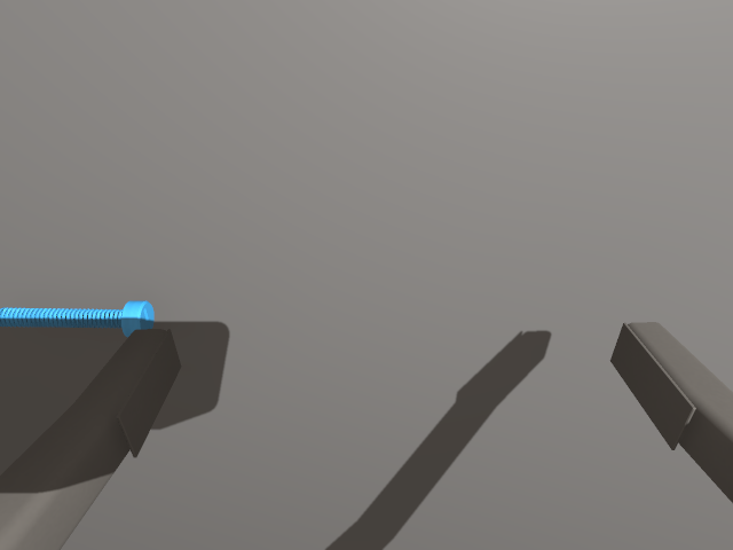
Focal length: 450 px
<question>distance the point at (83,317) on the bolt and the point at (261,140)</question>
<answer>Approximately 2.6 inches.</answer>
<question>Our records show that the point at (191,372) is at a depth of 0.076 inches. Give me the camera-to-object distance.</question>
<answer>0.076 inches can't be right. It looks like about 5.3 inches.</answer>
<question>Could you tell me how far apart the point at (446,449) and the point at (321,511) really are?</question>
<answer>Roughly 2.3 inches in a straight line.</answer>
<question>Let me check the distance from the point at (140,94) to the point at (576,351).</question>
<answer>My estimate is 5.1 inches.</answer>
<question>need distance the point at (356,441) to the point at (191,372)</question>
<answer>It's about 2.3 inches.</answer>
